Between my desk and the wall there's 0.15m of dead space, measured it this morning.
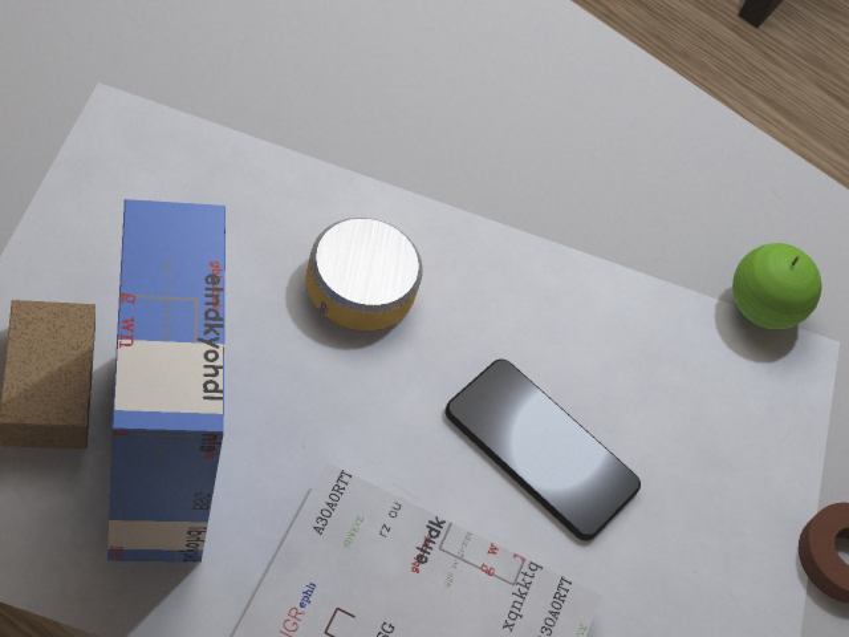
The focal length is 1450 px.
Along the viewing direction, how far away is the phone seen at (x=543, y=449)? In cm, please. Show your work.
Real size ≈ 14.2 cm
Opposite edges: (471, 382), (615, 514)
Apparent size = sqrt((615 - 471)^2 + (514 - 382)^2) = 195 px
Depth = focal length * real size / apparent size = 1450 * 14.2 / 195 = 105.6 cm
